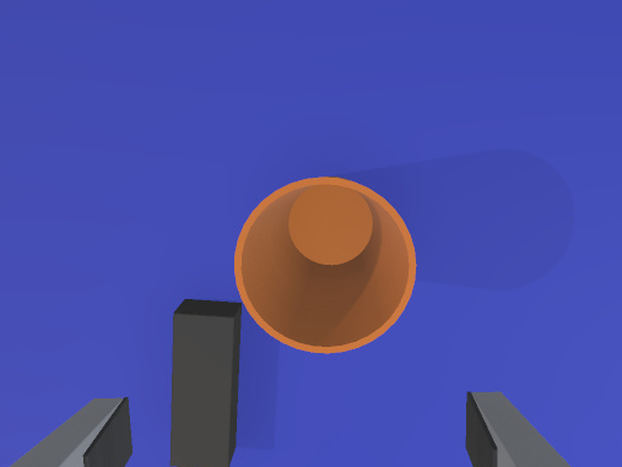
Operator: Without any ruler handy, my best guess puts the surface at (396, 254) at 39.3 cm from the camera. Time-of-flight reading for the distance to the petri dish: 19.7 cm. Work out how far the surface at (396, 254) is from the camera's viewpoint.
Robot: 29 cm
